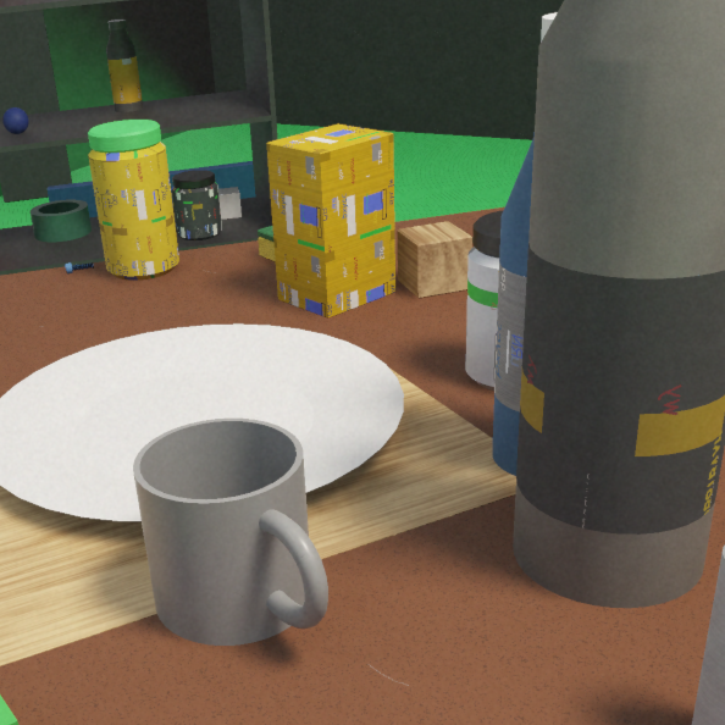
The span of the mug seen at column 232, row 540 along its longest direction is 106 mm.
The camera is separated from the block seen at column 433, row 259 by 788 mm.
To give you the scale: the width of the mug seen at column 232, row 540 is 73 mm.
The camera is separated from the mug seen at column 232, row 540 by 427 mm.
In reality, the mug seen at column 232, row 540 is 73 mm wide.
